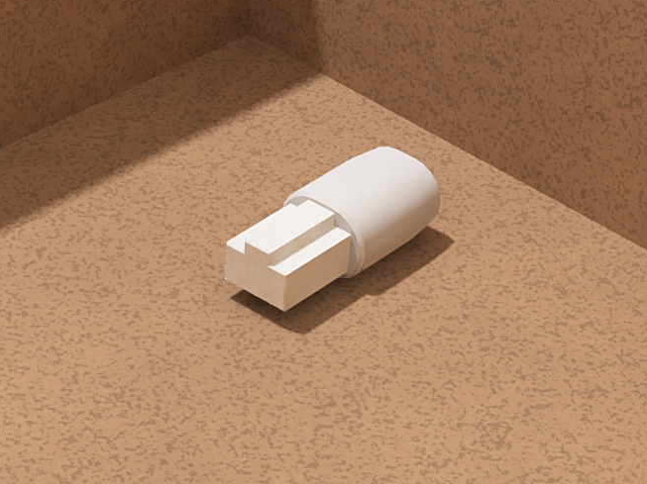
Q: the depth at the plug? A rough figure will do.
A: 16in
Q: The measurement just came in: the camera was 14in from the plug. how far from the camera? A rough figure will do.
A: 14in
